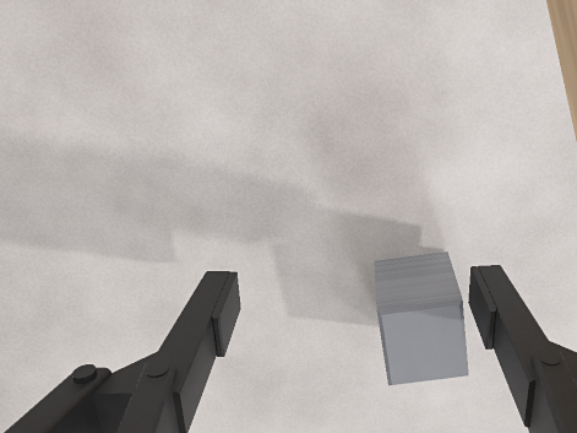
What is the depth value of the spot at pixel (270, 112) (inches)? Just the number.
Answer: 6.6
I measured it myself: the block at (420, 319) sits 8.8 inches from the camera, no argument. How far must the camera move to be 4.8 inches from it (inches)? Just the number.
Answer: 4
